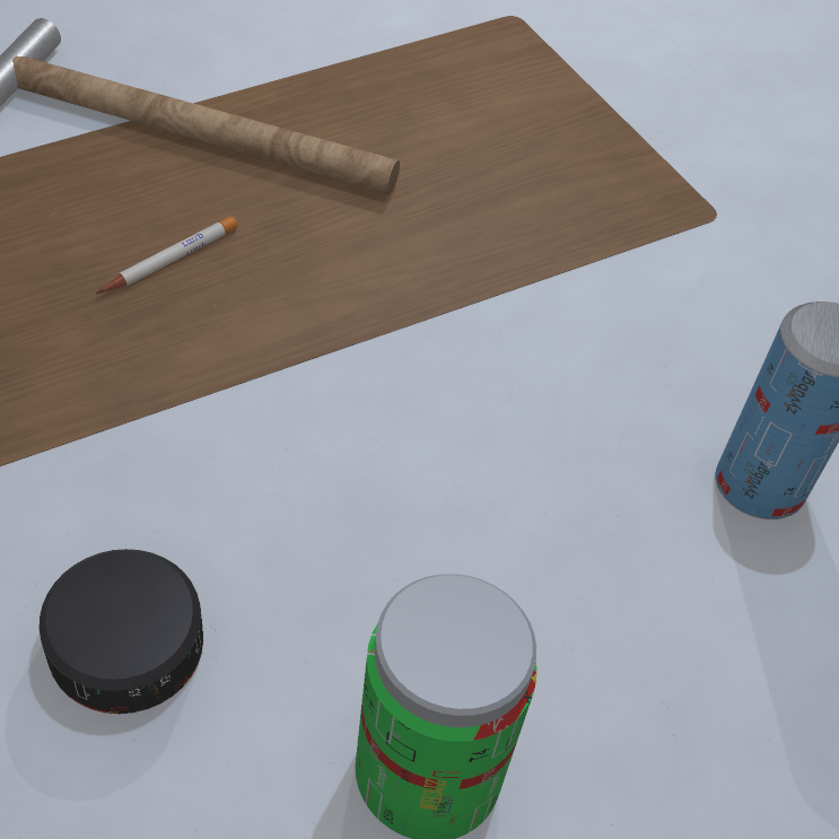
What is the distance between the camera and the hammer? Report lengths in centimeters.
94 centimetres

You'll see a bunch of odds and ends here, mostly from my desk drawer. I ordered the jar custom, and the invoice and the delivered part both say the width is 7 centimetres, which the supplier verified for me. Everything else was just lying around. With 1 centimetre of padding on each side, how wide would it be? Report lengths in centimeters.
9 centimetres

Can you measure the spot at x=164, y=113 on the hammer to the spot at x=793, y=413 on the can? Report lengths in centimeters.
51 centimetres

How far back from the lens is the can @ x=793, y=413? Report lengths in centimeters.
66 centimetres

